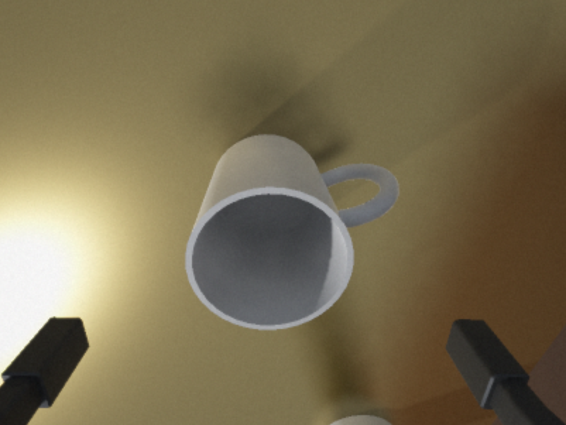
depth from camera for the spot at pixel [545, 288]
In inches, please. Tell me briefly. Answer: The camera is 12.3 in from the spot at pixel [545, 288].
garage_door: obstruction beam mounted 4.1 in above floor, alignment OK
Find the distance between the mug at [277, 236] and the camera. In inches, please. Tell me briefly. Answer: 10.5 in or so.
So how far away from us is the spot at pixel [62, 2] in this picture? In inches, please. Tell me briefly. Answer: It's 8 in away.
